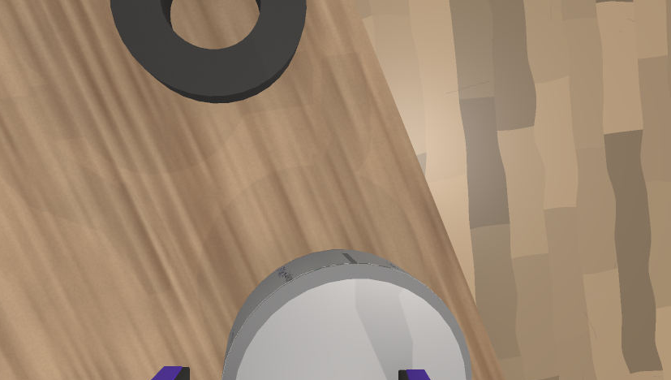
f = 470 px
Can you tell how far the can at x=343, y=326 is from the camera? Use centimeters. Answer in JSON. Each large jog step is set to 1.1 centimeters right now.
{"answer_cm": 15.1}
